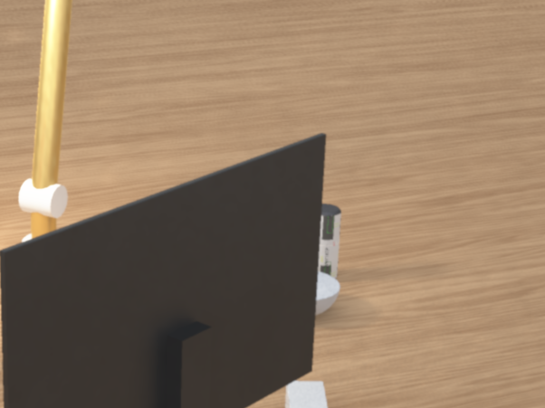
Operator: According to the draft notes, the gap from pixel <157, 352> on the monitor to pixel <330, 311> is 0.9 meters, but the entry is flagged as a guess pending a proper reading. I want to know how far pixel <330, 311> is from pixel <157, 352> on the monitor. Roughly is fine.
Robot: 0.8 meters.
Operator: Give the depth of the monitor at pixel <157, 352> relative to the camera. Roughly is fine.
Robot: 1.8 meters.
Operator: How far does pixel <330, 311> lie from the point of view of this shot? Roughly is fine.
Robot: 2.5 meters.
